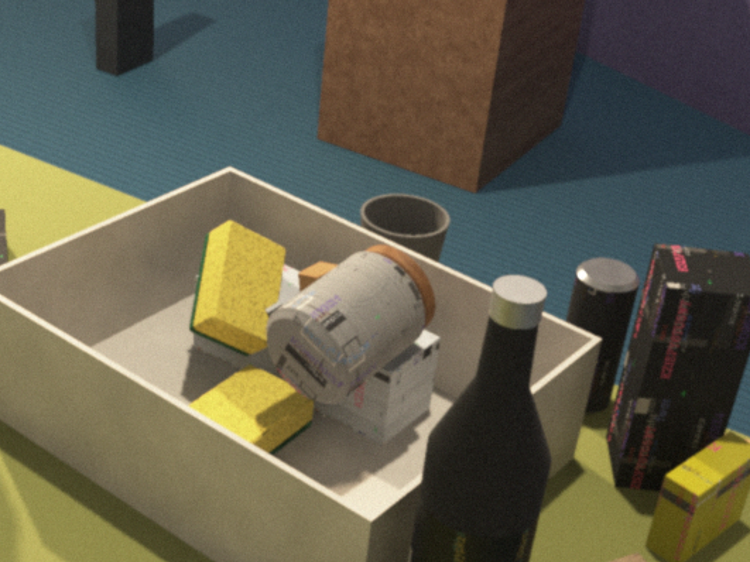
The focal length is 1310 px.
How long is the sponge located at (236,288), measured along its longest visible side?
around 102 mm
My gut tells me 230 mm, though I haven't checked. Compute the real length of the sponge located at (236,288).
around 102 mm
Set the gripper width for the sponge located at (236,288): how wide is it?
around 69 mm
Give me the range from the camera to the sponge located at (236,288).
around 1089 mm
